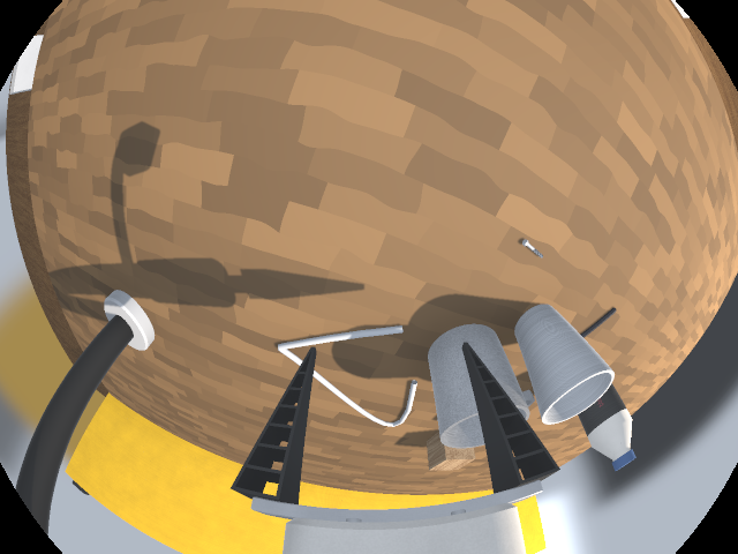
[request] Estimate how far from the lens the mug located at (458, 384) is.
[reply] I'd estimate 171 mm.
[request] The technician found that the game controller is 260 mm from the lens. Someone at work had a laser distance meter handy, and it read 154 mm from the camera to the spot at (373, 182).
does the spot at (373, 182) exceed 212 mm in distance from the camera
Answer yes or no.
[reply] no
